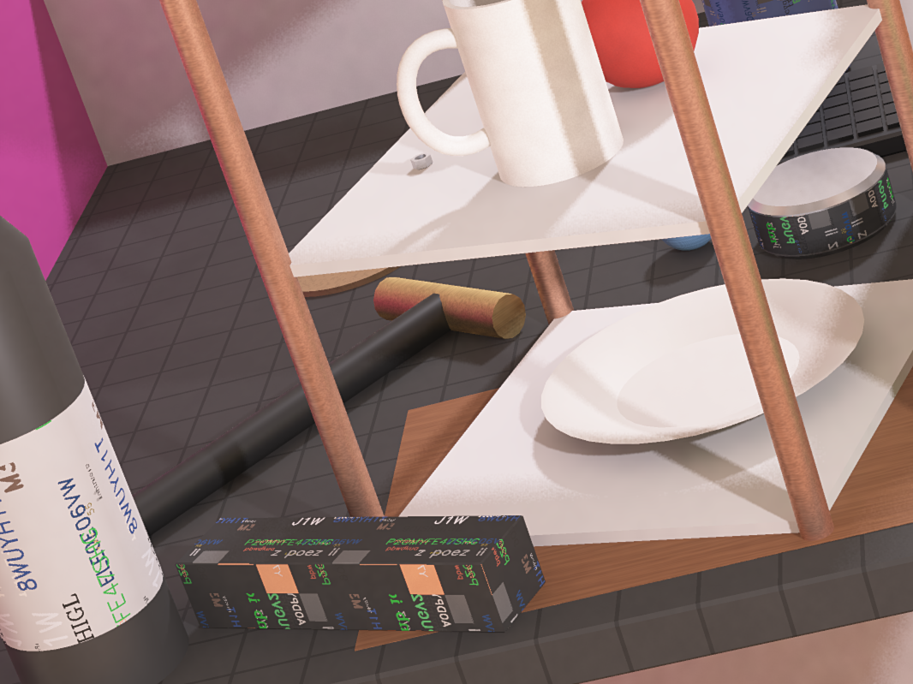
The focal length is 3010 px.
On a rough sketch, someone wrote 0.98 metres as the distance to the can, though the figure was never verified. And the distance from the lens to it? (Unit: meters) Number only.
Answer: 1.74
